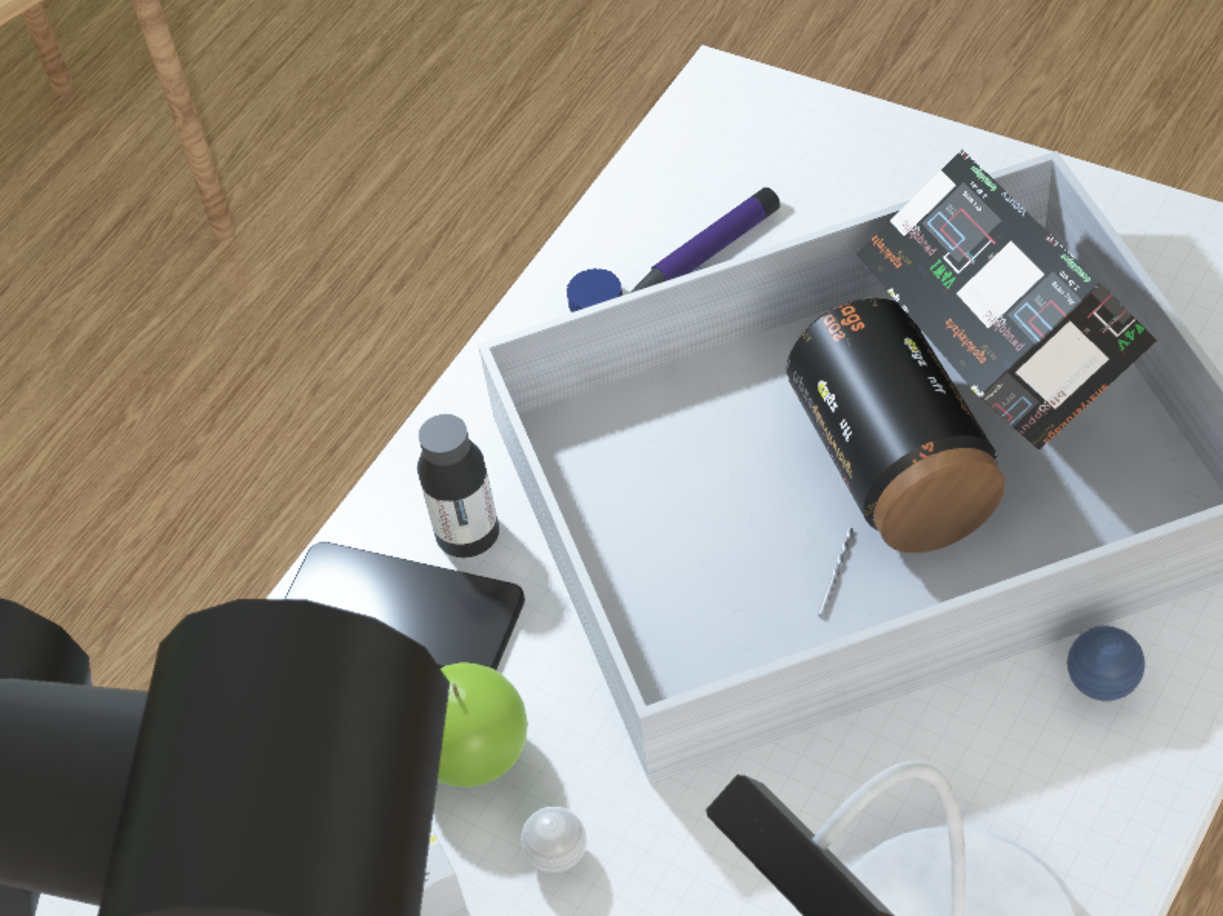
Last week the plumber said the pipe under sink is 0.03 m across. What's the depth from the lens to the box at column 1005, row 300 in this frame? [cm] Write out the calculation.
True size ≈ 9.1 cm
Opposite edges: (946, 357), (1059, 244)
Size in pixels = sqrt((1059 - 946)^2 + (357 - 244)^2) = 160 px
Focal length ≈ 2060 px
Depth = focal length * true size / size in pixels = 2060 * 9.1 / 160 = 117.2 cm
